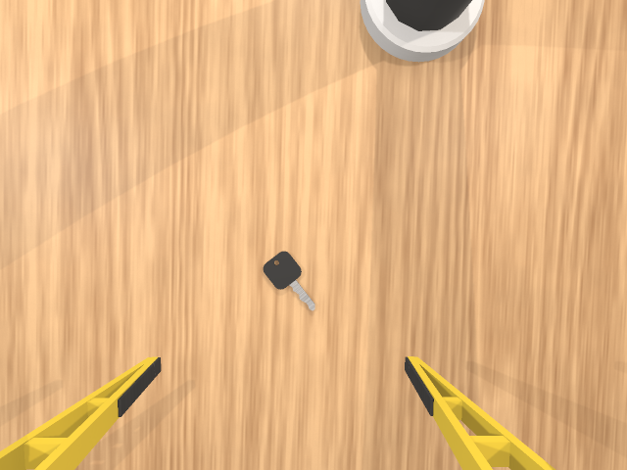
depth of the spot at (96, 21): 29.1 cm
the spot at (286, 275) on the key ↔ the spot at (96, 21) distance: 23.7 cm
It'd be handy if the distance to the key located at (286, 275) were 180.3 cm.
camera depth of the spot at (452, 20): 27.9 cm
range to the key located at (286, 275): 30.2 cm
